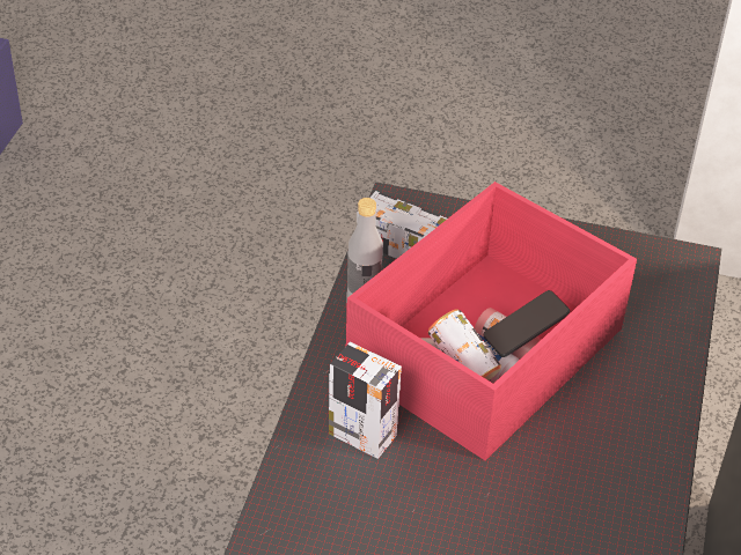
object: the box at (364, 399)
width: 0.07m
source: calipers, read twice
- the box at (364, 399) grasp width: 0.07m.
